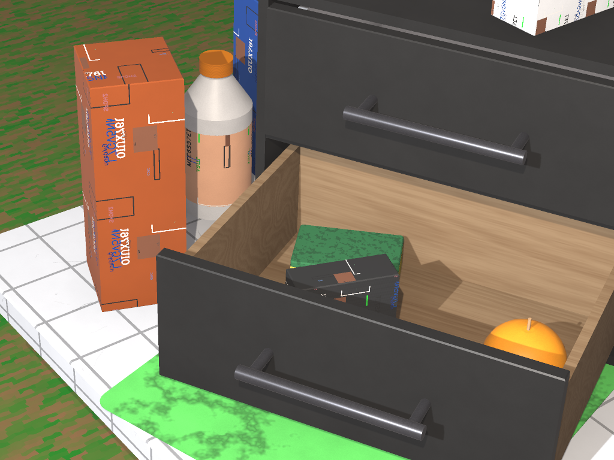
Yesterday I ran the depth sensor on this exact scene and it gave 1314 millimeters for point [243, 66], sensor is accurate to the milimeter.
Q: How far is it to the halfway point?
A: 657 millimeters.
